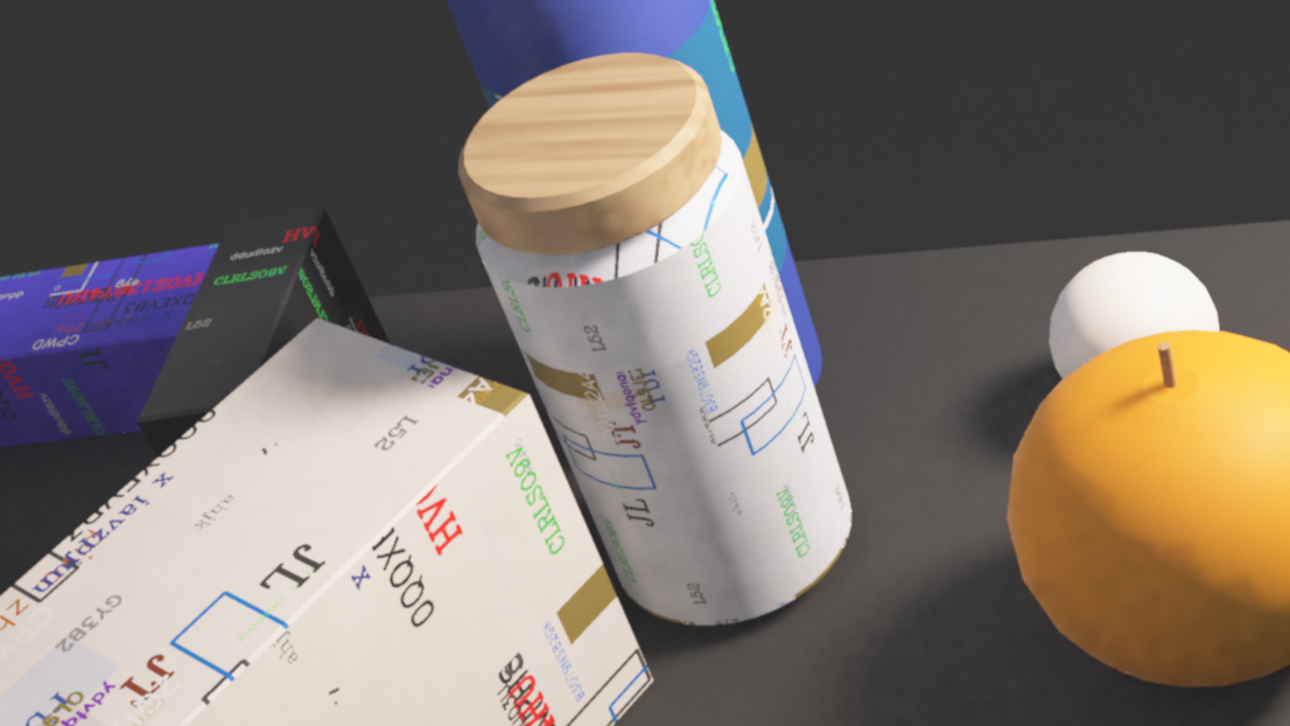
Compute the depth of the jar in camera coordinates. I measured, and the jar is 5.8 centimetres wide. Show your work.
Physical size ≈ 5.8 cm (given)
Endpoints: (536, 382), (785, 299)
Size in the image = √((785 − 536)² + (382 − 299)²) = 262 px
Focal length ≈ 2020 px
Distance from the camera = focal length × physical size ÷ size in the image = 2020 × 5.8 ÷ 262 = 44.7 cm
